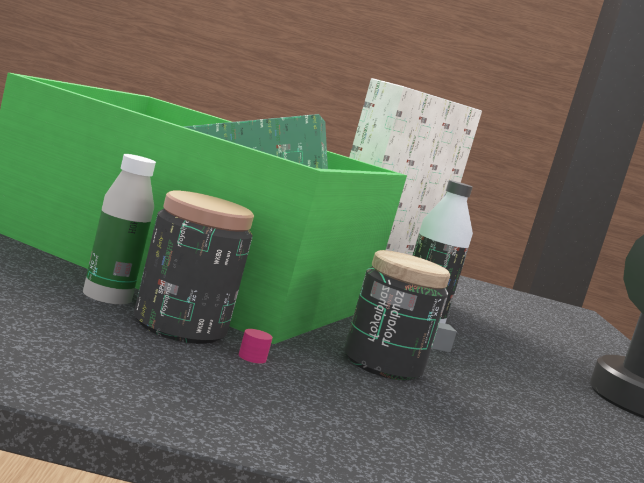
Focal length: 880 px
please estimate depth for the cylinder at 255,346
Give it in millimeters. 762 mm
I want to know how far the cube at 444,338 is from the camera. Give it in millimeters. 972 mm
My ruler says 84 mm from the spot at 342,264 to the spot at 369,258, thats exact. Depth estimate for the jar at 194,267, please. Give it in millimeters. 753 mm
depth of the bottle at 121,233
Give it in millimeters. 810 mm
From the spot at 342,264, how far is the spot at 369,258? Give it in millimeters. 84 mm
